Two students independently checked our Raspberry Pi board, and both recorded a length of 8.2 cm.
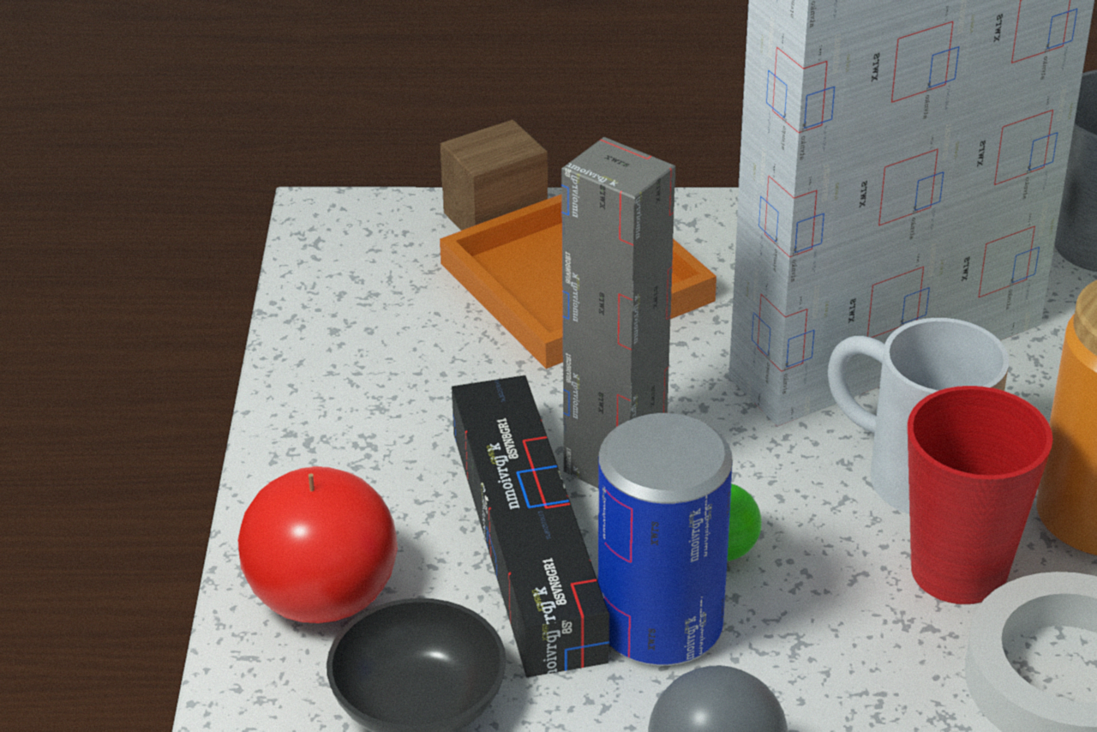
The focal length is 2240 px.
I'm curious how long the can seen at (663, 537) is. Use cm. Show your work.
Distance from the camera ≈ 113.5 cm
Opposite edges: (660, 665), (667, 413)
Size in the image = √((667 - 660)² + (665 - 413)²) = 252 px
Real size = distance from the camera × size in the image / focal length = 113.5 × 252 / 2240 = 12.8 cm
